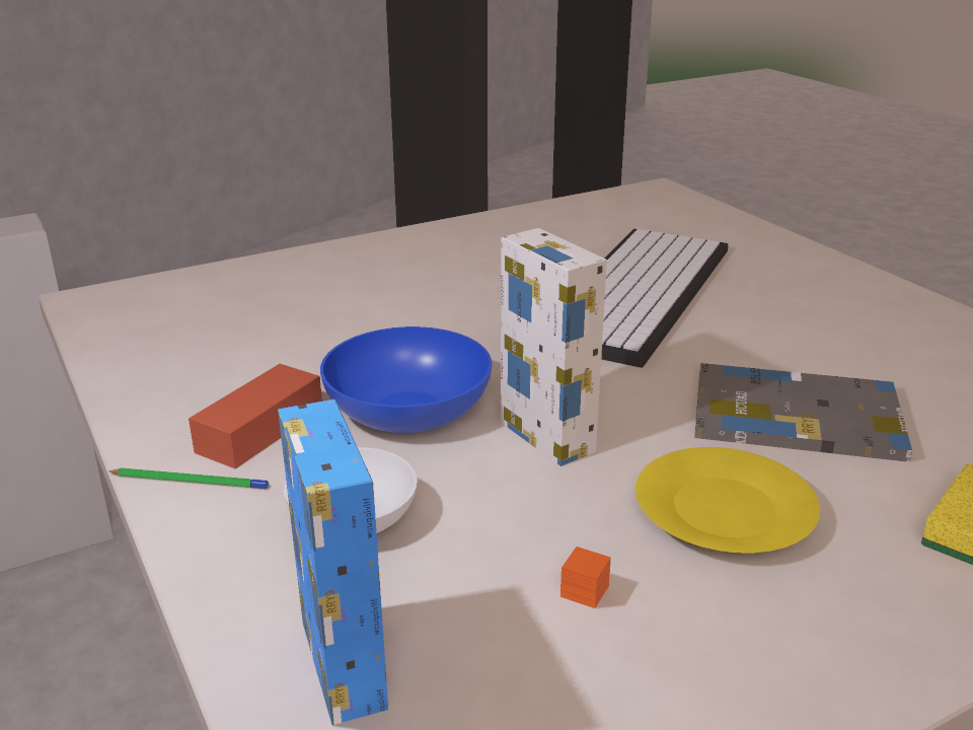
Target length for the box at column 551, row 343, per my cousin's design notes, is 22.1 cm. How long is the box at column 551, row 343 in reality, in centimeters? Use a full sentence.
The overall length of the box at column 551, row 343 works out to 19.4 cm.

